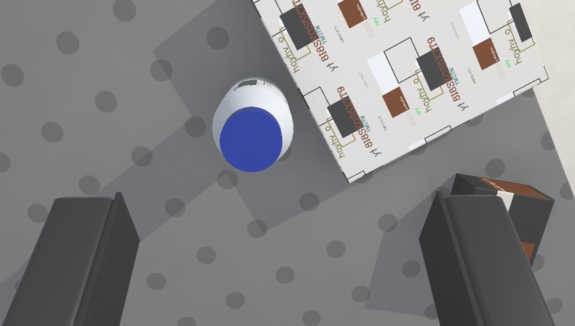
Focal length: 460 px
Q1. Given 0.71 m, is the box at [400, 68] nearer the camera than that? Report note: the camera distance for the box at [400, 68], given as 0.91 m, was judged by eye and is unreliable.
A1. yes

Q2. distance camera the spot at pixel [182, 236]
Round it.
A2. 0.34 m

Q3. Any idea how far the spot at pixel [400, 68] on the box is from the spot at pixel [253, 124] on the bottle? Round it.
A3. 0.11 m

